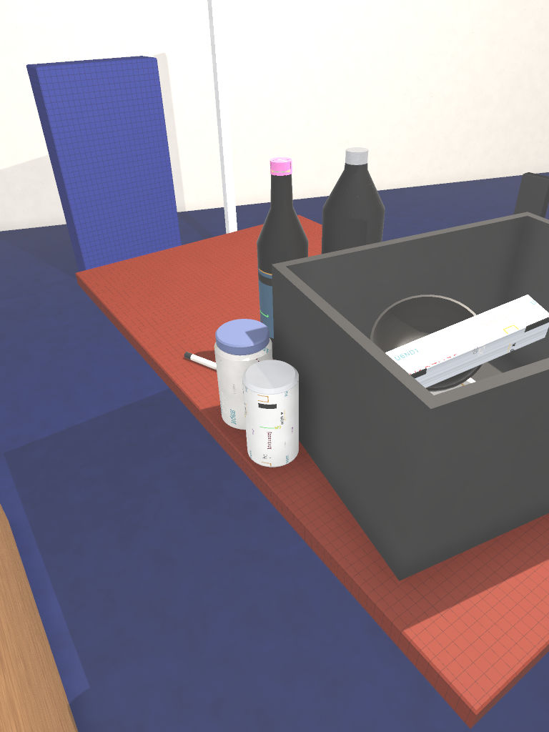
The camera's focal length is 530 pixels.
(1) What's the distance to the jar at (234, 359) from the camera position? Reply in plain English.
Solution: Roughly 64.4 cm.
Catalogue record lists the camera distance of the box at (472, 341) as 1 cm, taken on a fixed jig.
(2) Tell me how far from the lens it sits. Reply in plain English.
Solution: It looks closer to 56.4 cm, so I'd double-check that 1 cm.
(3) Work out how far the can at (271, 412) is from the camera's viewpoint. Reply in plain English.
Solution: It's roughly 60.1 cm from the lens.
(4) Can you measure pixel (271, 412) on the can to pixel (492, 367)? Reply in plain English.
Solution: Around 40.6 cm, point to point.
